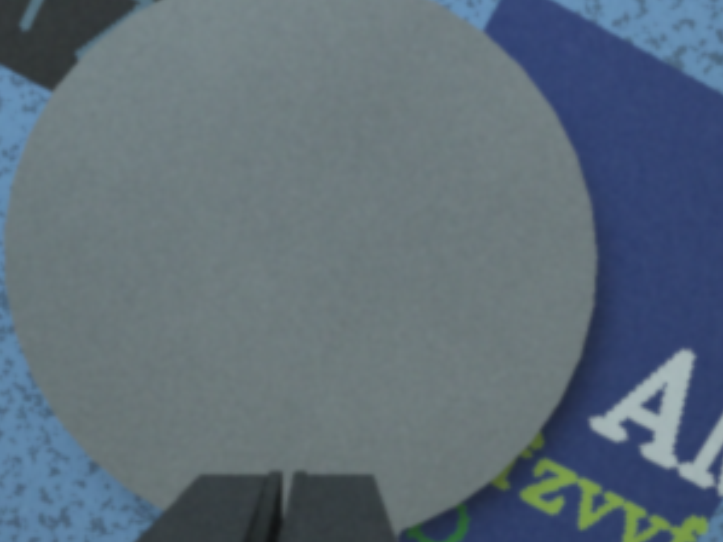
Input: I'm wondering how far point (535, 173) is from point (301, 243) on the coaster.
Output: 1.4 inches
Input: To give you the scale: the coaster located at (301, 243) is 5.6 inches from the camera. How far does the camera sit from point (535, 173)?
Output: 5.4 inches
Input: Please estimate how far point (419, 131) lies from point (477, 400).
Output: 1.7 inches
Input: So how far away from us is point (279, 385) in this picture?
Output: 5.8 inches
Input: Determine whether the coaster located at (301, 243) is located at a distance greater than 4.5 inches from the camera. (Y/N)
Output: Y
